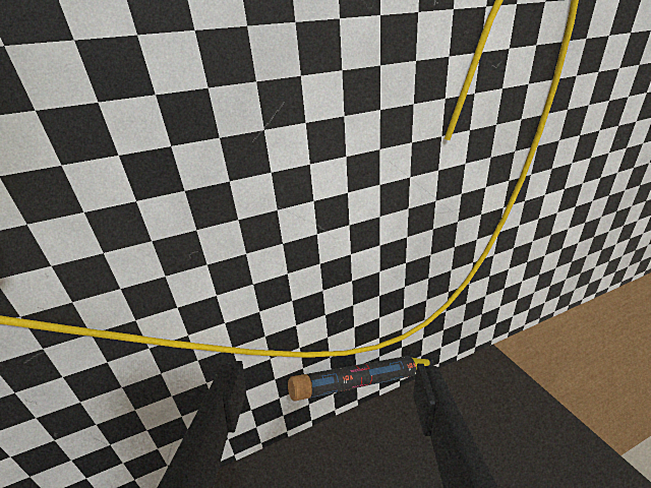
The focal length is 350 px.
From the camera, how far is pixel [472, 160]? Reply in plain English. 206 mm from the camera.
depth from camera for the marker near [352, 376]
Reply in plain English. Its depth is about 235 mm.
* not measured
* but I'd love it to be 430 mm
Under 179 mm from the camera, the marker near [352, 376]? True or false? false
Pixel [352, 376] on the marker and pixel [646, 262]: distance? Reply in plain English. ~345 mm
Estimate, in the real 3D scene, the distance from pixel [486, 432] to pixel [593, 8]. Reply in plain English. Looks like 578 mm.
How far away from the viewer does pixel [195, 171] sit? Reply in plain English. It's roughly 147 mm from the lens.
